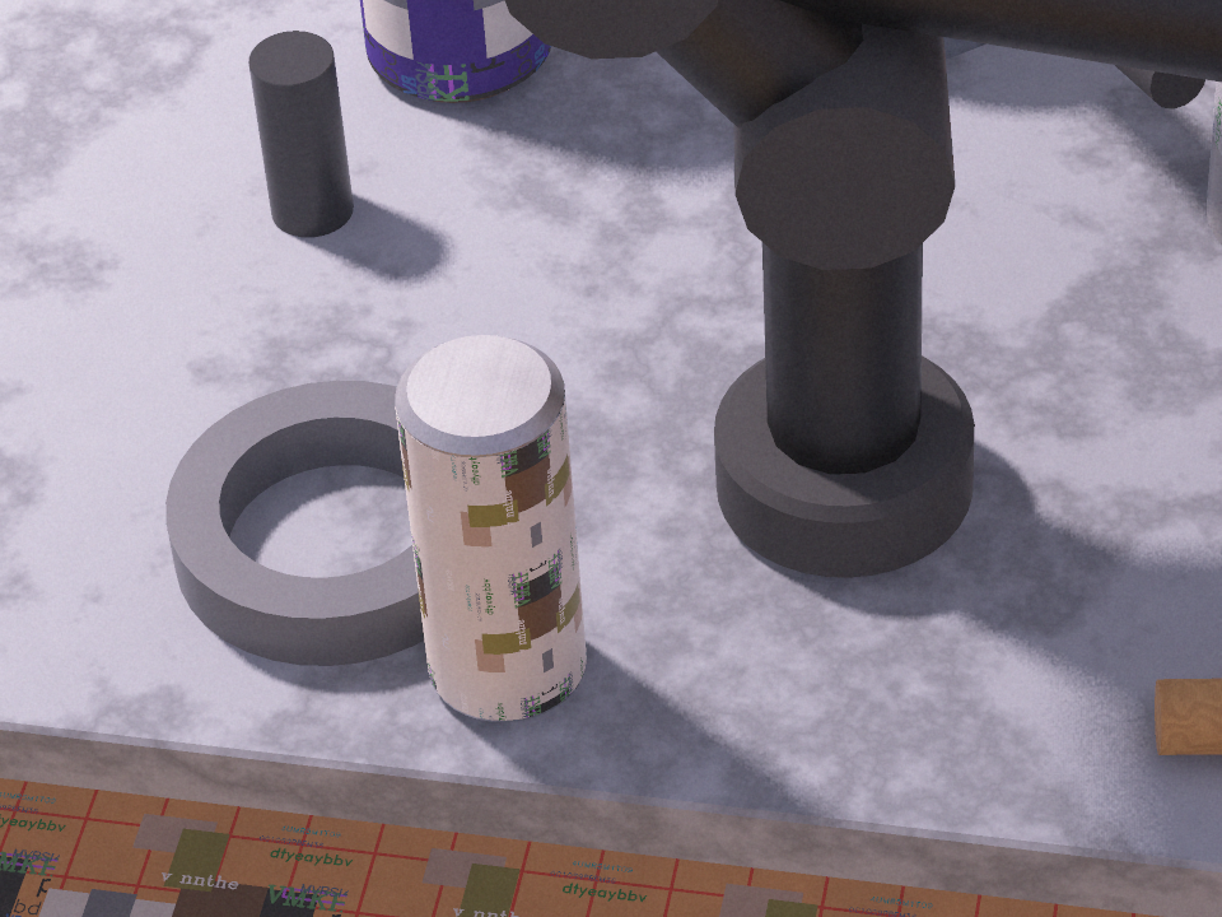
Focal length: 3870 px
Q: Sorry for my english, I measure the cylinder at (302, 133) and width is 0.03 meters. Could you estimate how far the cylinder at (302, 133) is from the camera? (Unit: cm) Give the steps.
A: True size ~ 3.0 cm (your figure)
Edges: (259, 140), (342, 128)
Size in the image = sqrt((342 - 259)**2 + (140 - 128)**2) = 84 px
Distance from the camera = focal length * true size / size in the image = 3870 * 3.0 / 84 = 138.2 cm
